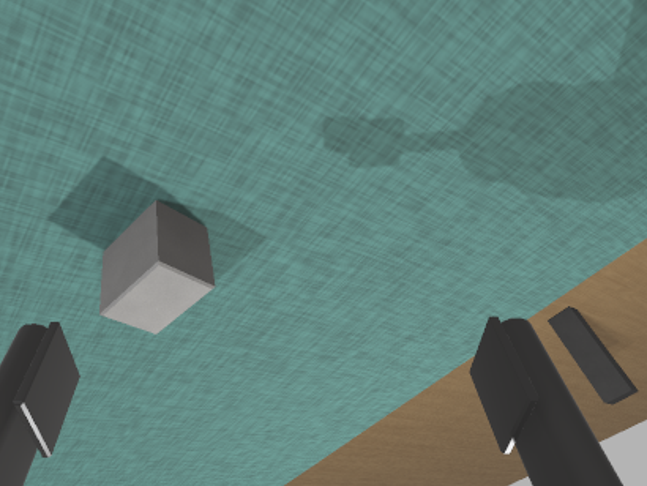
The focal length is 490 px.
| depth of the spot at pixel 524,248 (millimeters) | 373 |
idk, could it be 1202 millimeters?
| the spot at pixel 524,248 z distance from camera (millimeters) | 373 |
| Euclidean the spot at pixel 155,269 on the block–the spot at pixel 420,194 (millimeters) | 162 |
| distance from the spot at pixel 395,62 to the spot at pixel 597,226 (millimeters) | 226 |
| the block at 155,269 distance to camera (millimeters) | 224 |
